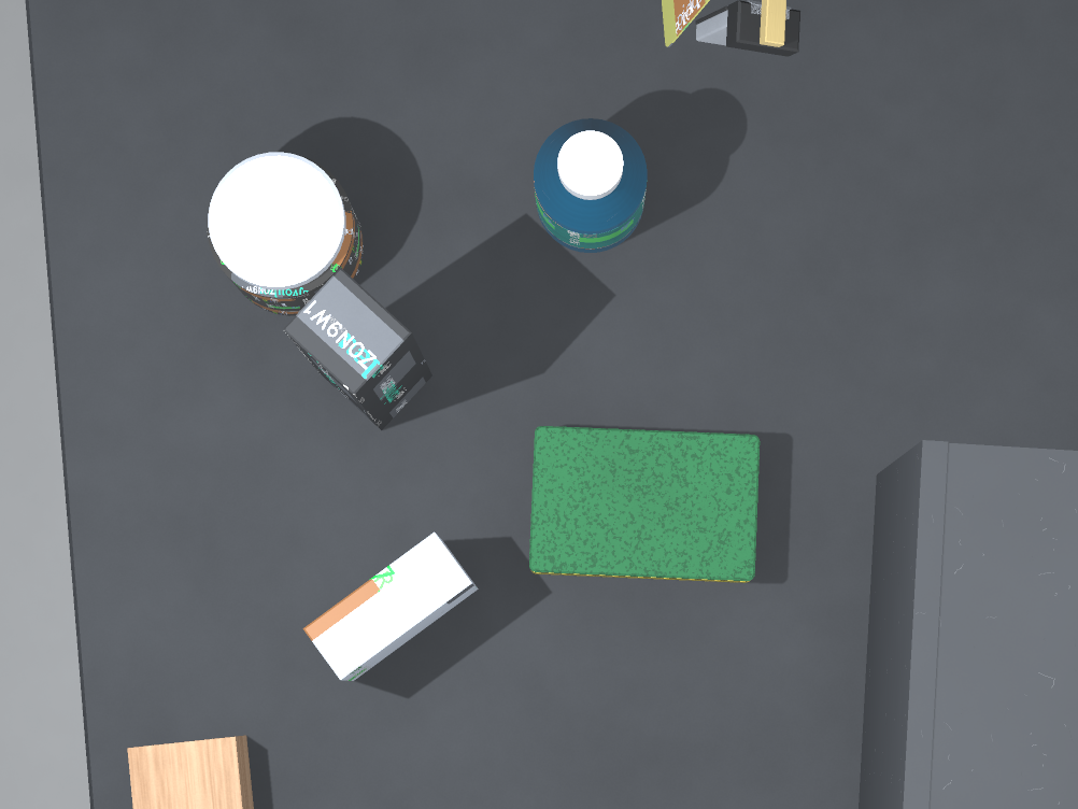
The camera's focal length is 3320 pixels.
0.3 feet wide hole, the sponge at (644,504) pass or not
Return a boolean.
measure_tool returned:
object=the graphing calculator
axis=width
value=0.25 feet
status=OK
true
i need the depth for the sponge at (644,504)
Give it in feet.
5.2 feet
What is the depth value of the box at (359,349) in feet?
4.7 feet
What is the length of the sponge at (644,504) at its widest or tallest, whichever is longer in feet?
0.4 feet
